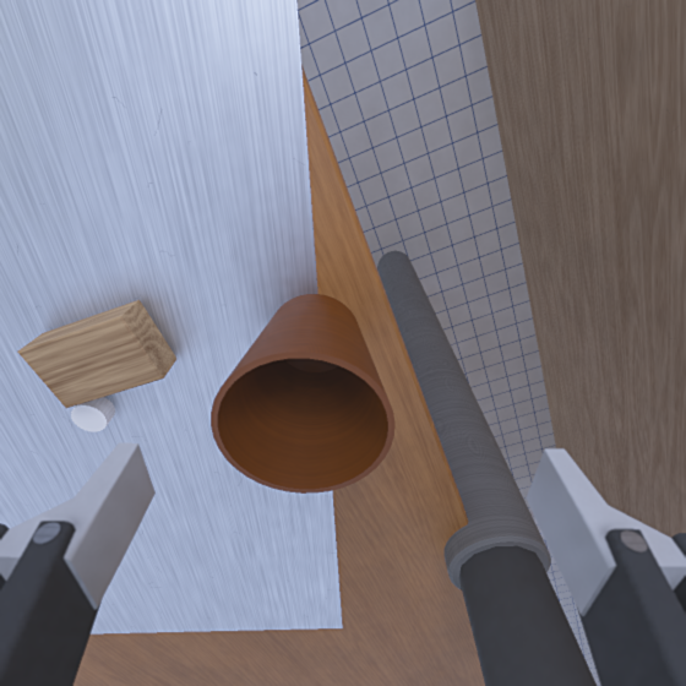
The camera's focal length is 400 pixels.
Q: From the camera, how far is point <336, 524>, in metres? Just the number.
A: 0.357
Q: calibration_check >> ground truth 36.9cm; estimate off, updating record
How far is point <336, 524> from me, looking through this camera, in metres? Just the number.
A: 0.369
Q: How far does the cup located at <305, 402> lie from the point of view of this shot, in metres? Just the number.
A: 0.257
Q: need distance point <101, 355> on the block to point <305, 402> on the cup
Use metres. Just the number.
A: 0.129
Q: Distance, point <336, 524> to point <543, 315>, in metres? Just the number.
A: 0.928
